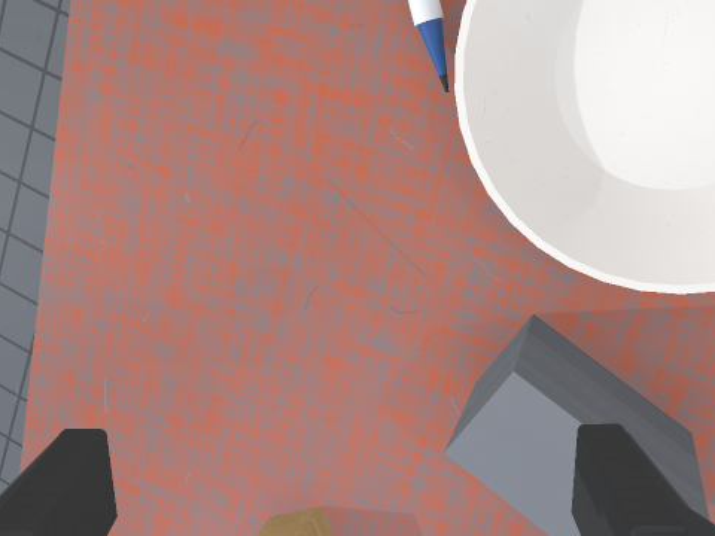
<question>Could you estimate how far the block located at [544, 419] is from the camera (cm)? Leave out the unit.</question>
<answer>23.6</answer>
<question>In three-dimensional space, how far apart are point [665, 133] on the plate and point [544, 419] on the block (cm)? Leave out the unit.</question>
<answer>10.8</answer>
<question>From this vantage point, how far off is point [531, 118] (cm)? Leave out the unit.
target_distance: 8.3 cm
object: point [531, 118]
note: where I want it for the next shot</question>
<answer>26.5</answer>
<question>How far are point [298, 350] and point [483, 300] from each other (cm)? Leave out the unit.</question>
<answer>8.6</answer>
